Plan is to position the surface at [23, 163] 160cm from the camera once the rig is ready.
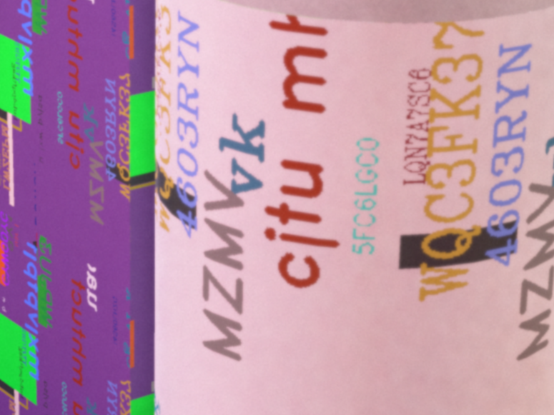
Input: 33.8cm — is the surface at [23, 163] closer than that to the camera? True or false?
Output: False
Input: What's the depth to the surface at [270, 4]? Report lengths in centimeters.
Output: Approx. 37.4cm
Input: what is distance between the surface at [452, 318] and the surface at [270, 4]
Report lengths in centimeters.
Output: Approx. 7.1cm
